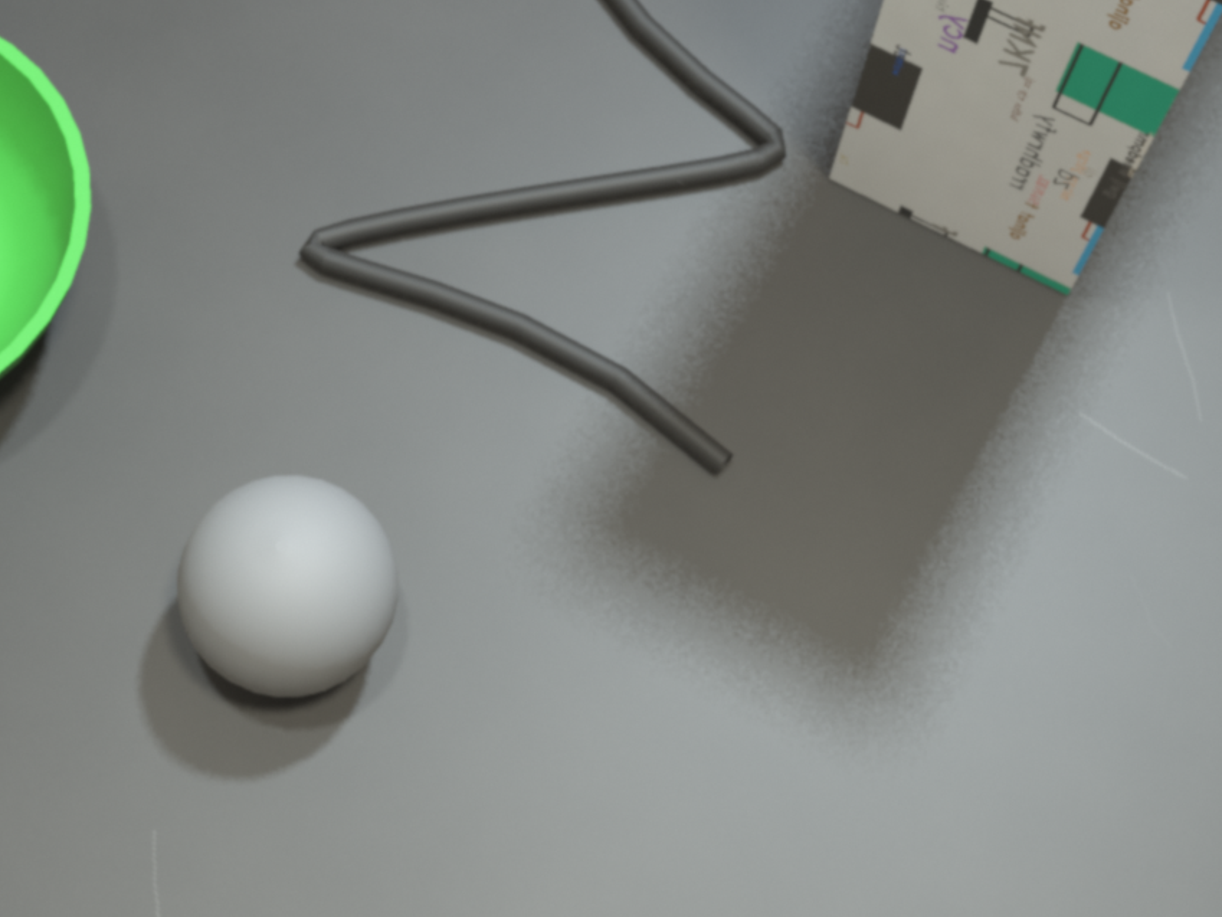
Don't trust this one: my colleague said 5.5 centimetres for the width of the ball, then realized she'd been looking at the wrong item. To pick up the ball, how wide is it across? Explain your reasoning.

Distance from the camera ≈ 43.2 cm
Edge pixels: (177, 585), (397, 585)
Size in the image = 397 - 177 = 220 px
Focal length ≈ 2270 px
Actual size = distance from the camera * size in the image / focal length = 43.2 * 220 / 2270 = 4.2 cm
